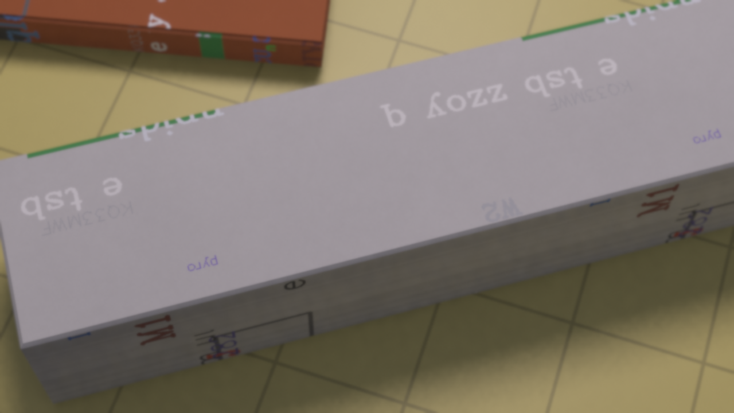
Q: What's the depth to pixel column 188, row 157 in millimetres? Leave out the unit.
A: 307
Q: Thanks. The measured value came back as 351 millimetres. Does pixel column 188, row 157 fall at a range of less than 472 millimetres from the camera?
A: yes
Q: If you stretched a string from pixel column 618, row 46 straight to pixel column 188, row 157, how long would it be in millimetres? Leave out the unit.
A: 120
